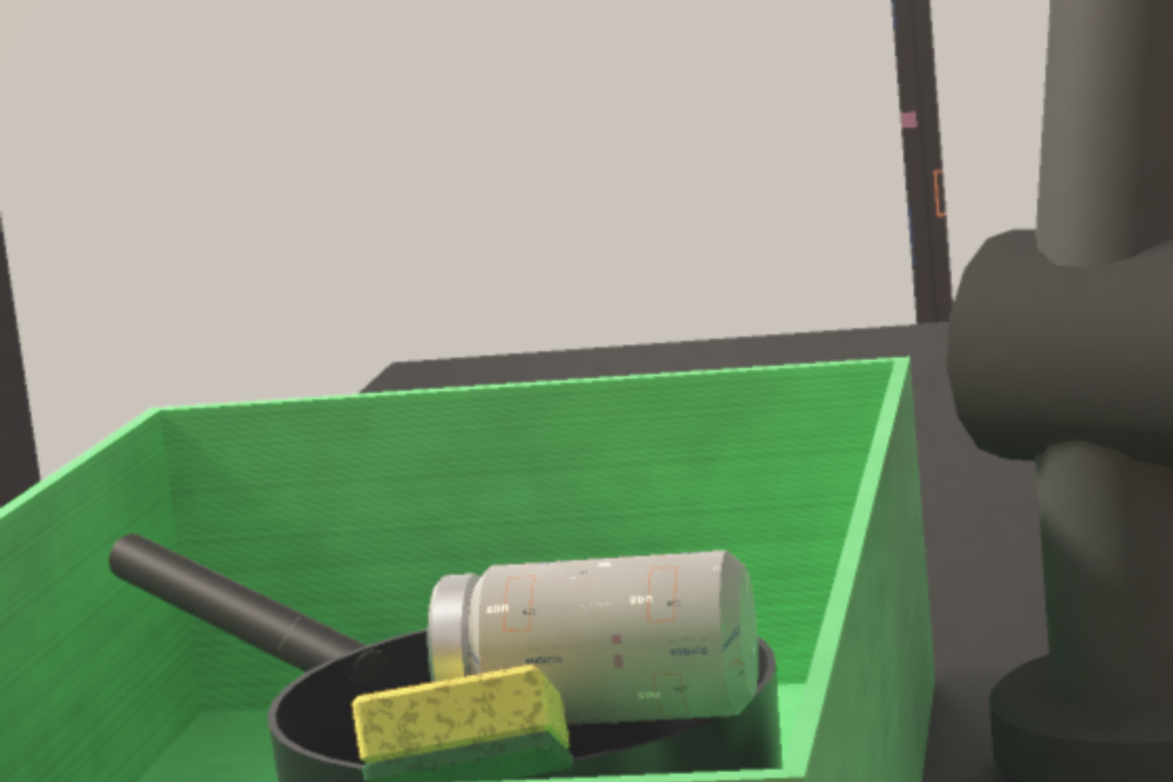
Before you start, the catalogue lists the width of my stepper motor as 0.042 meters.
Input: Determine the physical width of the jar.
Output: ~0.059 meters
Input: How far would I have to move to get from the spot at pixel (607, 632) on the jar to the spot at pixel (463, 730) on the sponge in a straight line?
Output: ~0.113 meters
